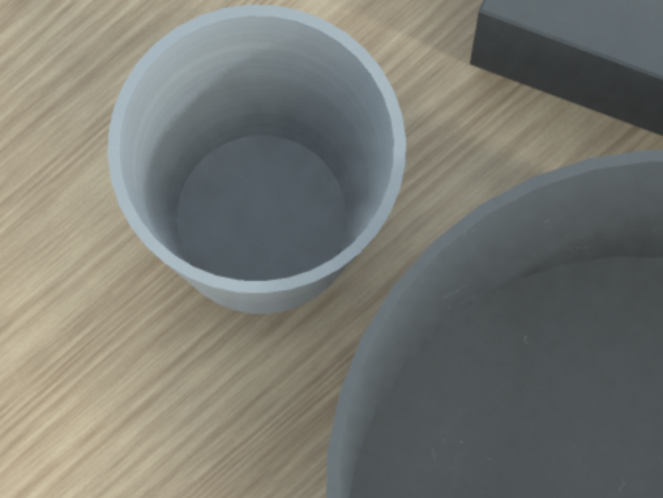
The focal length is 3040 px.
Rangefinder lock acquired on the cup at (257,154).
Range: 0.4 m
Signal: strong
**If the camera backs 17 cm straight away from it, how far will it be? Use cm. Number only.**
57

